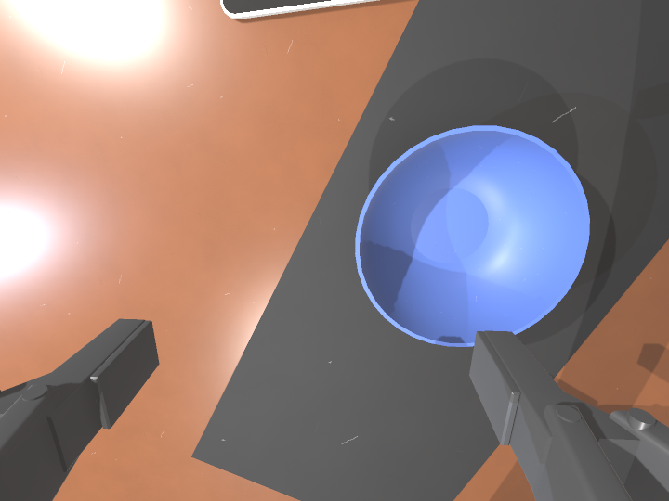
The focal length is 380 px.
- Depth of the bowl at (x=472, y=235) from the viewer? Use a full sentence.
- The bowl at (x=472, y=235) has a depth from the camera of 316mm.
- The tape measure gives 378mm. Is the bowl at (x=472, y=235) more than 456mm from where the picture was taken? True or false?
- false
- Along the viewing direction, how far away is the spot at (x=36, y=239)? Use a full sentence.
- The camera depth at the spot at (x=36, y=239) is 397mm.
